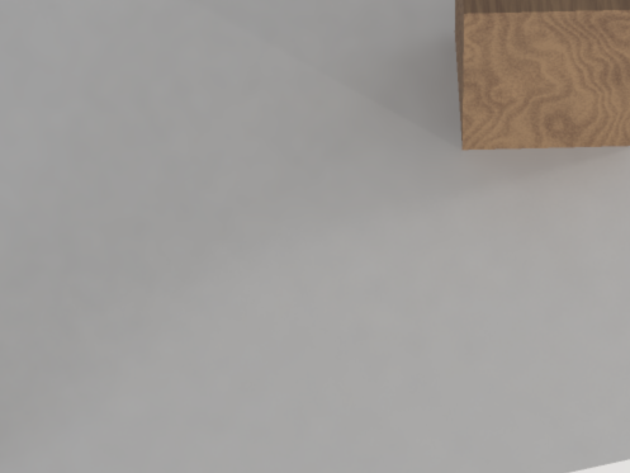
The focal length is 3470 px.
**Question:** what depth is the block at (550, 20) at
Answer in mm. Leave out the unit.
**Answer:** 985

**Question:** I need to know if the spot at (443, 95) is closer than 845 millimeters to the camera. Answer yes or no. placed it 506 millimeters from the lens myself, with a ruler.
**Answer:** Yes.

